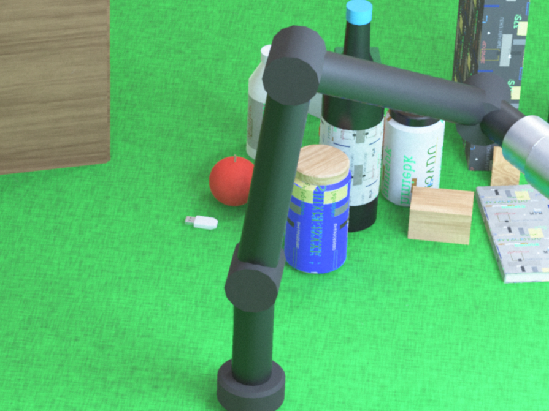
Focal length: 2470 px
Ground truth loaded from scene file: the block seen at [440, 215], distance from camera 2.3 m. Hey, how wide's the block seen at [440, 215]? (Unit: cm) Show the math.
Distance from the camera = 230.0 cm (given)
Opposite edges: (409, 212), (471, 218)
Size in pixels = sqrt((471 - 409)**2 + (218 - 212)**2) = 62 px
True size = distance from the camera * size in pixels / focal length = 230.0 * 62 / 2470 = 5.8 cm
